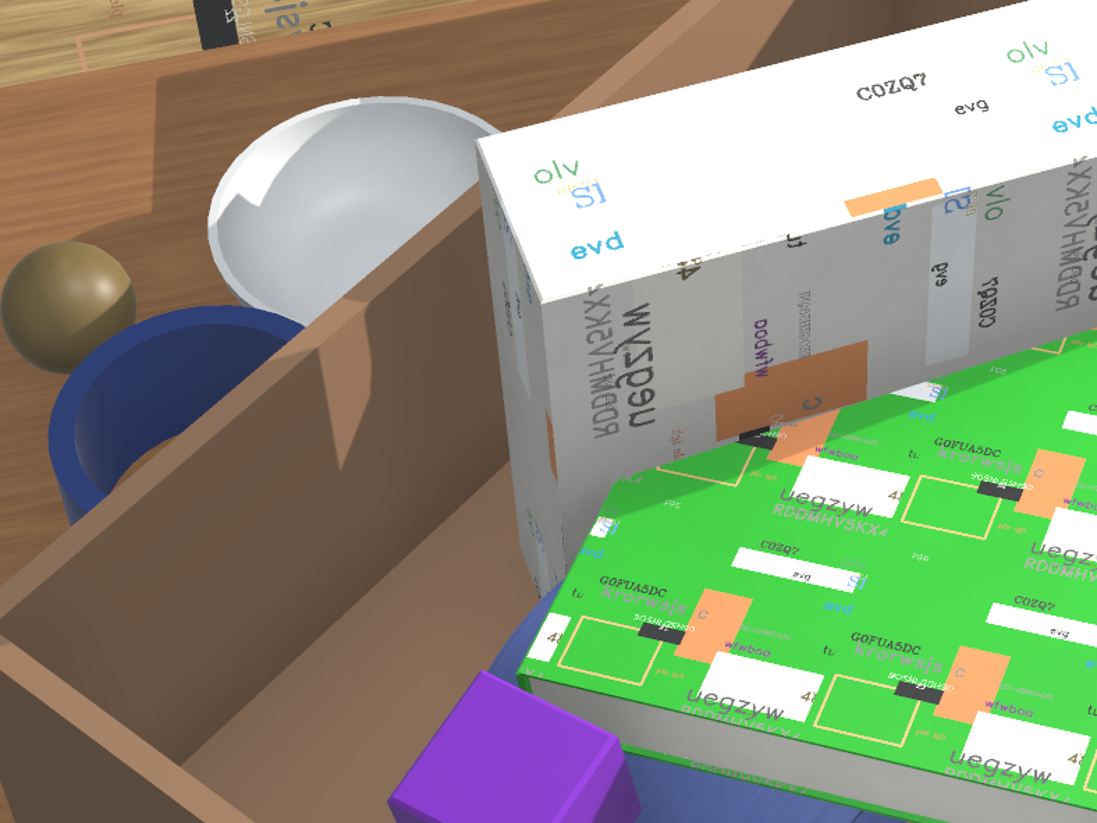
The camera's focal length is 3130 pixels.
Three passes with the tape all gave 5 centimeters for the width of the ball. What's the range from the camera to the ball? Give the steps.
True span = 5.0 cm (given)
Edge pixels: (11, 343), (116, 261)
Span in the image = √((116 − 11)² + (343 − 261)²) = 133 px
Depth = focal length × true span / span in the image = 3130 × 5.0 / 133 = 117.7 cm
